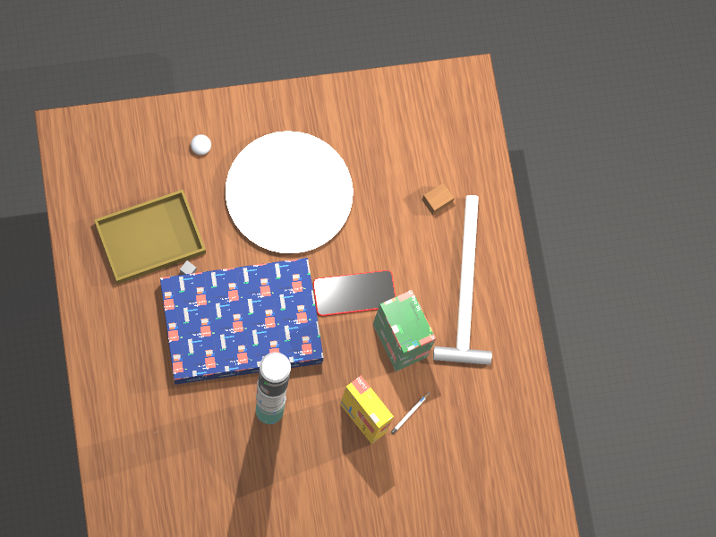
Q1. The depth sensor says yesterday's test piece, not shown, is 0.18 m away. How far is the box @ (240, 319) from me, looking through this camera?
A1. 3.78 m

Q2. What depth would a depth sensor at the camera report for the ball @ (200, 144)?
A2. 3.88 m

